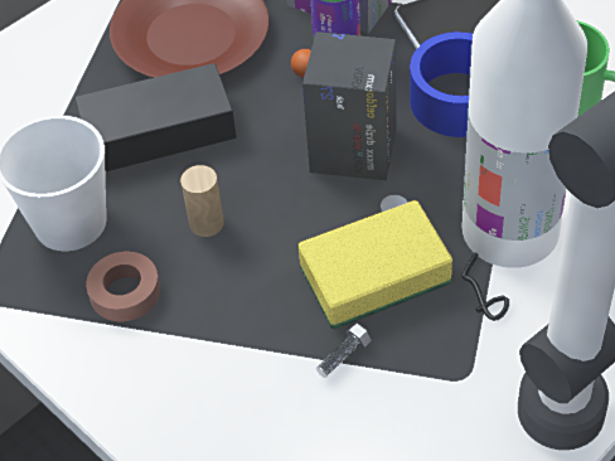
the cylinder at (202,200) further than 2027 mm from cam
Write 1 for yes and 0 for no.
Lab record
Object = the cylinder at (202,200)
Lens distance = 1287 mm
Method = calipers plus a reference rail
0.
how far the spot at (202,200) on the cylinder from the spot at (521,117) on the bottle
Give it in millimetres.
It comes to 337 mm.
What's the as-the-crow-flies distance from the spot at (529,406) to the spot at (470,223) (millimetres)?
Straight line: 205 mm.
